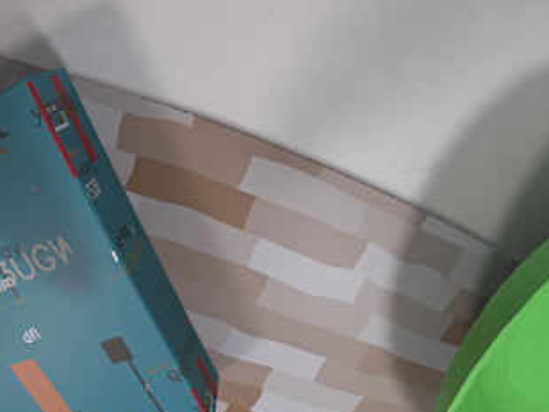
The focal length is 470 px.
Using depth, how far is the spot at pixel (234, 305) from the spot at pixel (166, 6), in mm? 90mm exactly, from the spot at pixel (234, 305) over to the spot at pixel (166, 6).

90

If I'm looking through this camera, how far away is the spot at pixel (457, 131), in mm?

128

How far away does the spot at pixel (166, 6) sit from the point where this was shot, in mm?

113

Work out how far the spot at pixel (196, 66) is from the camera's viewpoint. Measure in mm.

119

